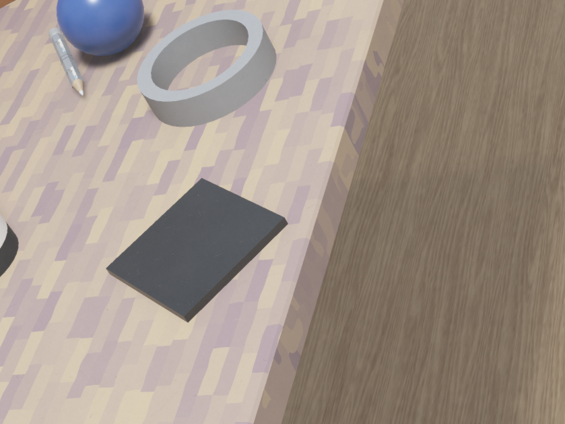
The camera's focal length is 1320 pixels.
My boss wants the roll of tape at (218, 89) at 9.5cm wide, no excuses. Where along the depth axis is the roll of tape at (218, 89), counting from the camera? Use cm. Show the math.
Actual span ≈ 9.5 cm
Opposite edges: (146, 101), (267, 35)
Span in the image = √((267 - 146)² + (101 - 35)²) = 138 px
Depth = focal length · actual span / span in the image = 1320 · 9.5 / 138 = 90.9 cm
